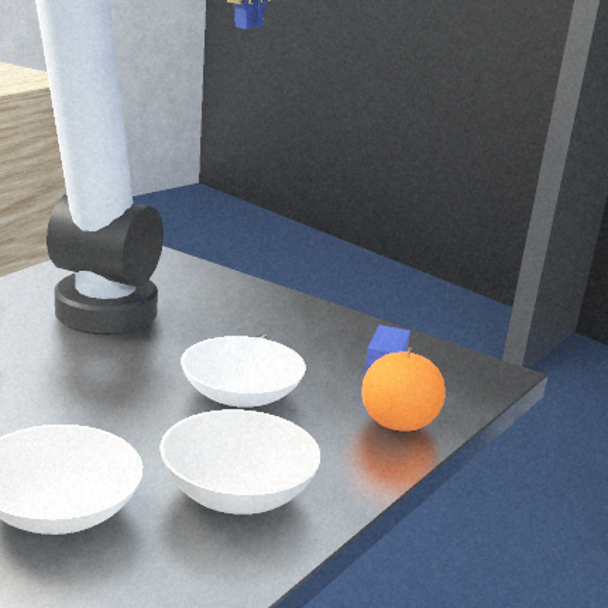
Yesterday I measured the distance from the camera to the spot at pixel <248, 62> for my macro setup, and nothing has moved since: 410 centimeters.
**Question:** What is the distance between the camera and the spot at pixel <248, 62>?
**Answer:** 410 centimeters.

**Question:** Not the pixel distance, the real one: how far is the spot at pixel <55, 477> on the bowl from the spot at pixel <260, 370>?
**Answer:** 27.9 centimeters.

